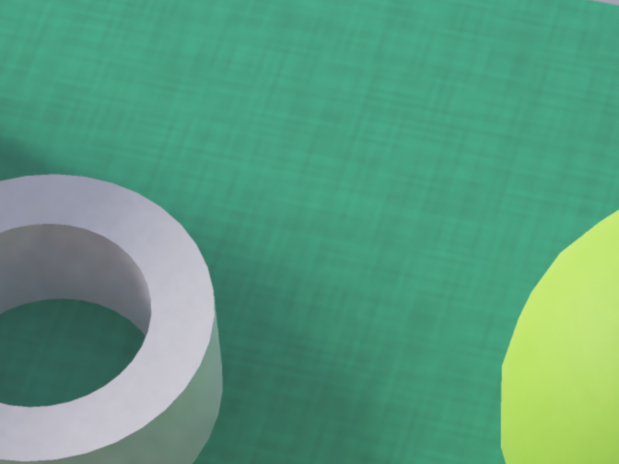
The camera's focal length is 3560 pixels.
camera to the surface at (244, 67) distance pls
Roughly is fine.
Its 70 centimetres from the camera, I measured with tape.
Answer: 70 centimetres.
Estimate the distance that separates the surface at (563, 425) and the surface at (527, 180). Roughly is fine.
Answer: 11 centimetres.
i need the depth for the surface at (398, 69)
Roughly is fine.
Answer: 70 centimetres.
